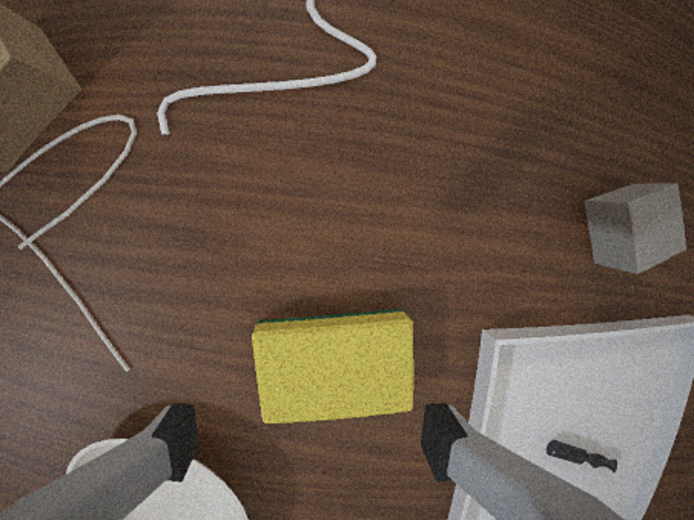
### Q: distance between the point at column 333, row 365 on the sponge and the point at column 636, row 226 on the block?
19.1 cm

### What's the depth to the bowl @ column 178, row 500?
24.7 cm

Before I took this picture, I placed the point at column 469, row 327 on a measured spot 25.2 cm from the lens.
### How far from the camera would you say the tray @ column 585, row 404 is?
26.8 cm

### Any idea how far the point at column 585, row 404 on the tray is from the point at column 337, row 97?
27.4 cm

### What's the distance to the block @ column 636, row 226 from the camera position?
20.5 cm

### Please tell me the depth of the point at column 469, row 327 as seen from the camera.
25.2 cm

